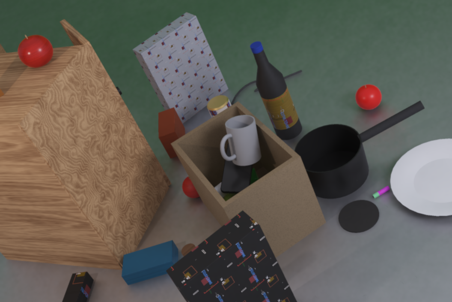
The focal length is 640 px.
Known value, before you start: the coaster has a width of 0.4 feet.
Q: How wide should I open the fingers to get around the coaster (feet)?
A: 0.4 feet
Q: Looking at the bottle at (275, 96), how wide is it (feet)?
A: 0.3 feet
